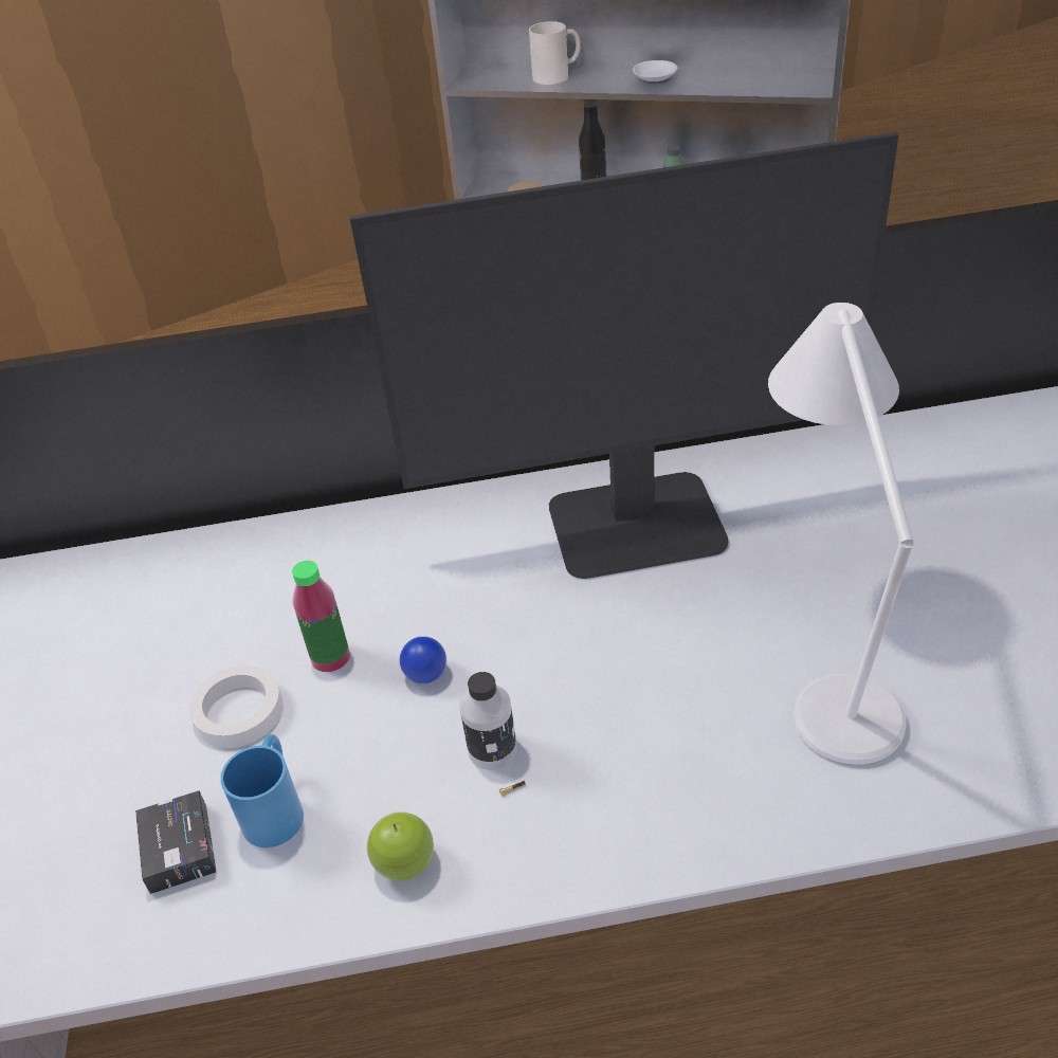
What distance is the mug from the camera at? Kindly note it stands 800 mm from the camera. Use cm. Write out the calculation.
Distance from the camera = 80.0 cm, as given
So the depth is 80.0 cm.
